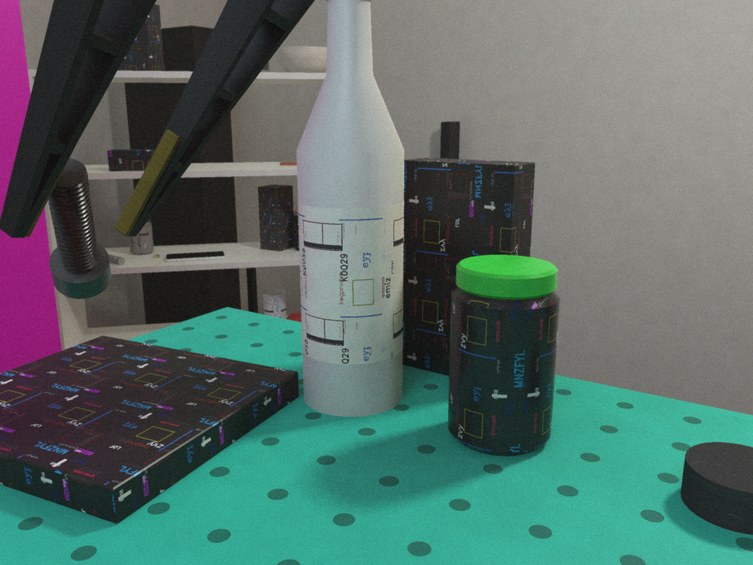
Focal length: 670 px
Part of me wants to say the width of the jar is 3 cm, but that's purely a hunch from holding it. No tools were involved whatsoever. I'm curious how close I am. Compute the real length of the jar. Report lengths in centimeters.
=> 12.7
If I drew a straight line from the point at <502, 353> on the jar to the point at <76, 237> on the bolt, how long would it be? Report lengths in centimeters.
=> 26.5
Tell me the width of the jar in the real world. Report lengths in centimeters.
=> 6.5
